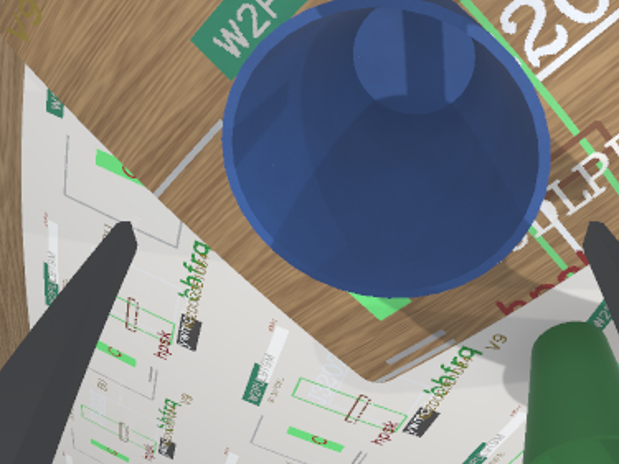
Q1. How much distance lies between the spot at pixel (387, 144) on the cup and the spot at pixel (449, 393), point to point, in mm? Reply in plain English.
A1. Somewhere around 193 mm.

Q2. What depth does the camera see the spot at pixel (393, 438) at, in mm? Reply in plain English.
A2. The camera is 373 mm from the spot at pixel (393, 438).

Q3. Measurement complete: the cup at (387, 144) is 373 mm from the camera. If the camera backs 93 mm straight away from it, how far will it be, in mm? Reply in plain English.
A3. It works out to 466 mm.

